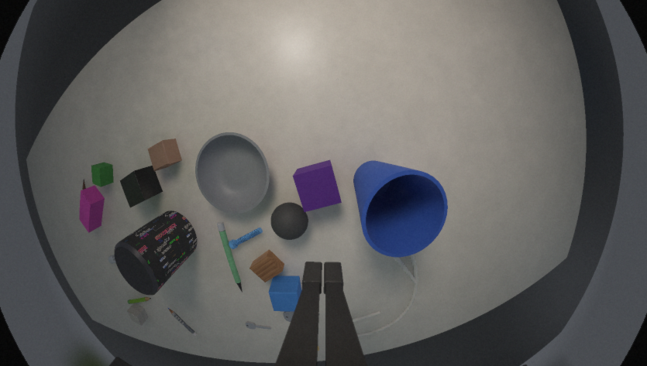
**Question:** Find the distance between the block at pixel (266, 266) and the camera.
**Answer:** approximately 26.1 centimetres

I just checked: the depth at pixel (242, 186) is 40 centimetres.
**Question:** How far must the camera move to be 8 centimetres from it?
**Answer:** 32 centimetres

